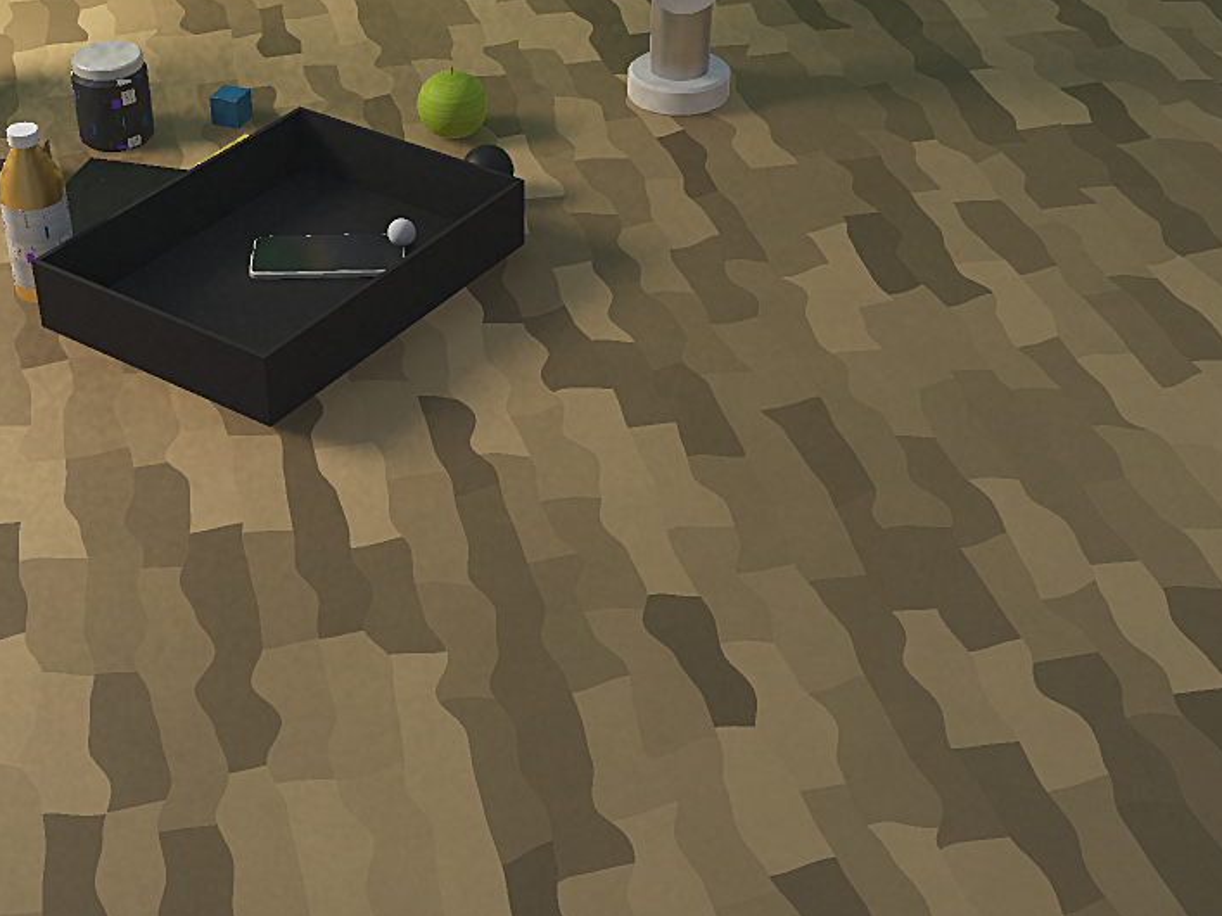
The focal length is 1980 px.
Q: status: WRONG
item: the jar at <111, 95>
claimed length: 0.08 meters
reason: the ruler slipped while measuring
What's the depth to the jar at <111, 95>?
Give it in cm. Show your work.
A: Actual span ≈ 12.1 cm
Edges: (105, 42), (118, 150)
Span in pixels = √((118 − 105)² + (150 − 42)²) = 109 px
Depth = focal length × actual span / span in pixels = 1980 × 12.1 / 109 = 219.8 cm
